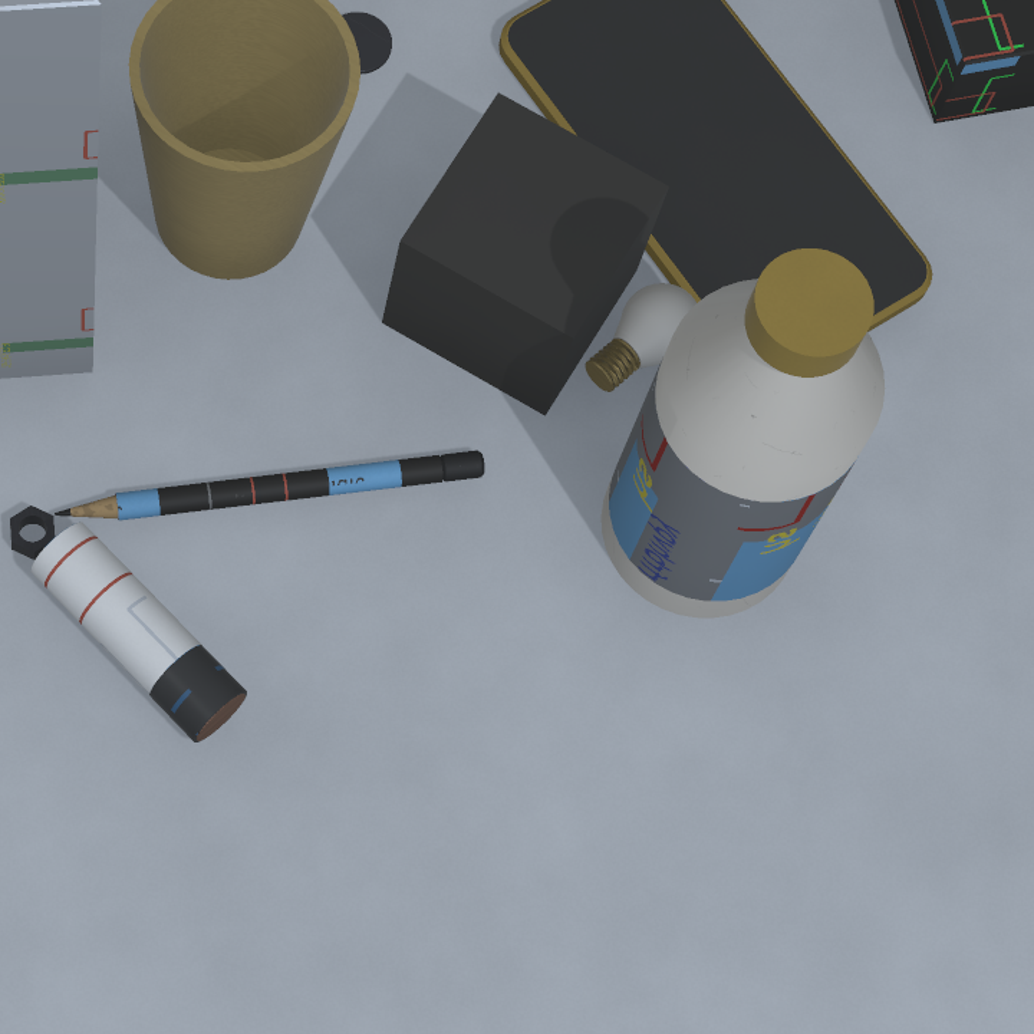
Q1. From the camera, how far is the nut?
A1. 0.956 m

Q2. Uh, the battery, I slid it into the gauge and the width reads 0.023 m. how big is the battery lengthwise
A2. 0.08 m

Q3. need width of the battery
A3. 0.023 m

